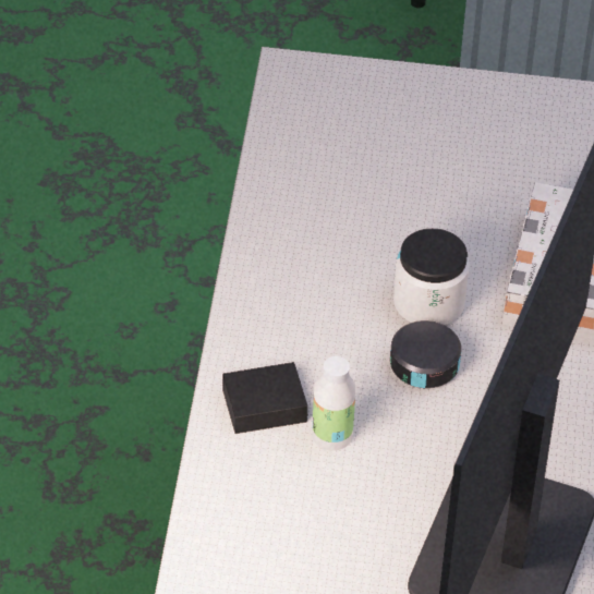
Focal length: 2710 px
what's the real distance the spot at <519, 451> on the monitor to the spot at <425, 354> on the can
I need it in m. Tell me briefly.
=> Roughly 0.3 m in a straight line.
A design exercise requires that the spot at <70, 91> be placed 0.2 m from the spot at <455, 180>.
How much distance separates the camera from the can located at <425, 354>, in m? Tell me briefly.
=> Somewhere near 3.2 m.
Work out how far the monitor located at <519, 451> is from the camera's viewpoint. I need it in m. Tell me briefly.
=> Somewhere near 2.9 m.
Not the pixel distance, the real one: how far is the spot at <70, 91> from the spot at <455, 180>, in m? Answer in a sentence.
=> They're about 1.5 m apart.
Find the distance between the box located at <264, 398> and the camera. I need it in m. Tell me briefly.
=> Approximately 3.2 m.
